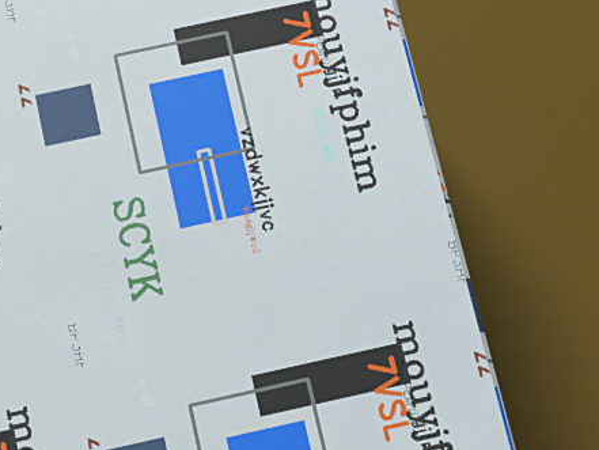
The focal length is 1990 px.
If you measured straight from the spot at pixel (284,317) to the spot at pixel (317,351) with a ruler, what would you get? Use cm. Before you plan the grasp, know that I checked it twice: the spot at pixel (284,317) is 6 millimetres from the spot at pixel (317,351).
0.6 centimeters
